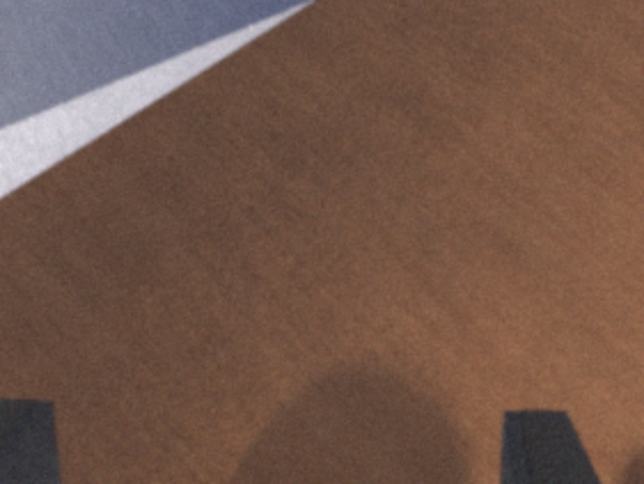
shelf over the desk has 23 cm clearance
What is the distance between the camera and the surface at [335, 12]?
~40.5 cm
